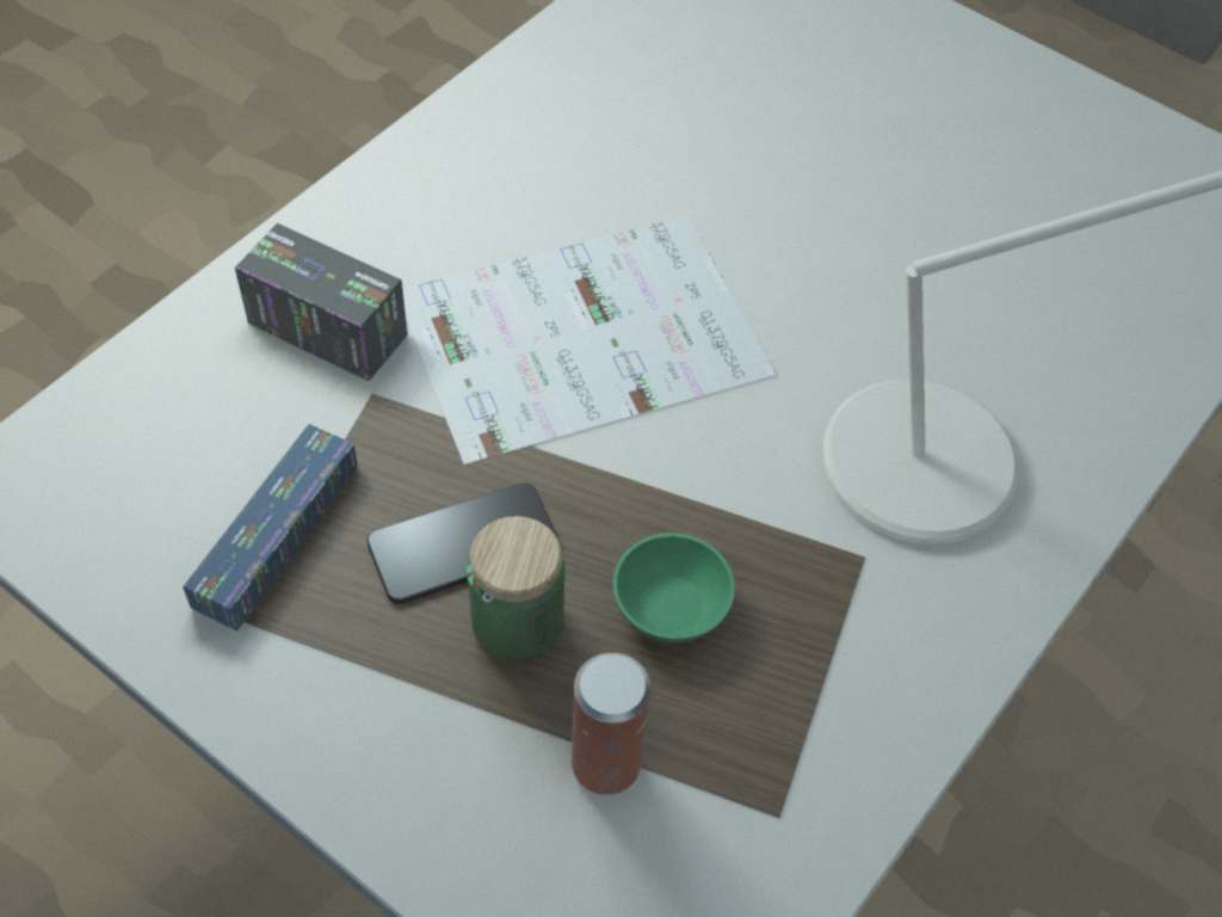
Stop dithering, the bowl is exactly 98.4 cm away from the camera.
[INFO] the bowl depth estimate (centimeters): 98.4
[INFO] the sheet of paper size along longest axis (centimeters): 23.2
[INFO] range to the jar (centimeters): 88.7
